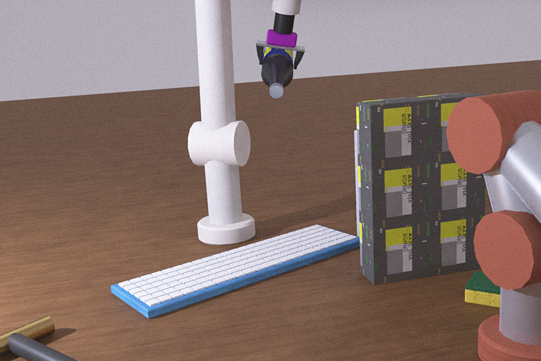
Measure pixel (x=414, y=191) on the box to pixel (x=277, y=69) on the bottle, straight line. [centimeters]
approx. 59.6 centimetres

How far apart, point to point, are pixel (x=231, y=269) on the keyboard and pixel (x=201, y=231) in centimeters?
approx. 20.4 centimetres

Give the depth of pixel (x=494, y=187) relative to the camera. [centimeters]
approx. 68.9 centimetres

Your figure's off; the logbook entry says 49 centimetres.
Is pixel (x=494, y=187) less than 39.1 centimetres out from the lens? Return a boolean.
false

